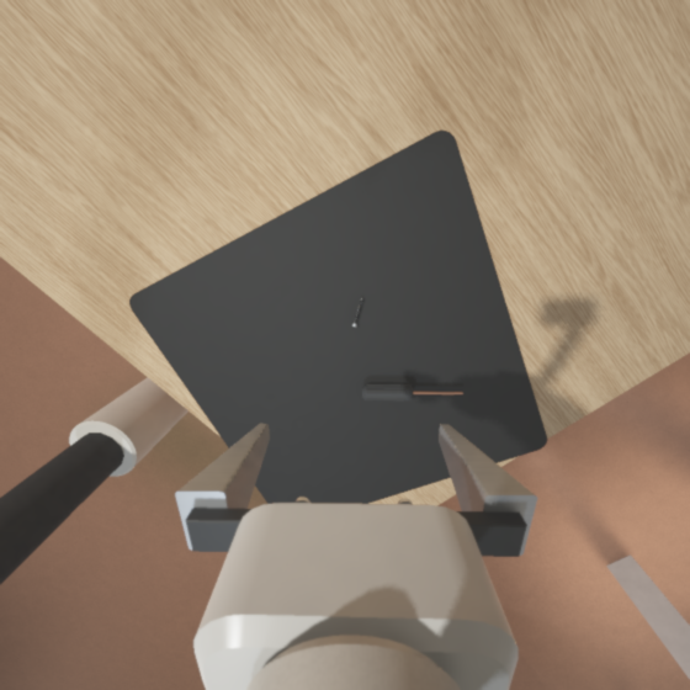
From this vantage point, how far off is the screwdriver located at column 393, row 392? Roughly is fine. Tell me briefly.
The z-distance from the camera to the screwdriver located at column 393, row 392 is 36cm.
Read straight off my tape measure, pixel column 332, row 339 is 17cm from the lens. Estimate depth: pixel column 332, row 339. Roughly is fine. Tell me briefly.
In camera coordinates, pixel column 332, row 339 has a depth of 17cm.
